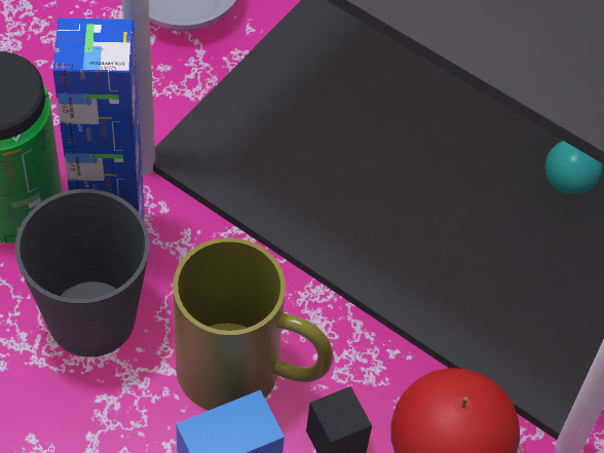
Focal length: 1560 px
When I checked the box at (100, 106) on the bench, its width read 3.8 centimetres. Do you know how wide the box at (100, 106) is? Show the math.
Physical size = 3.8 cm, as given
There's nothing to calculate: the width is 3.8 cm.
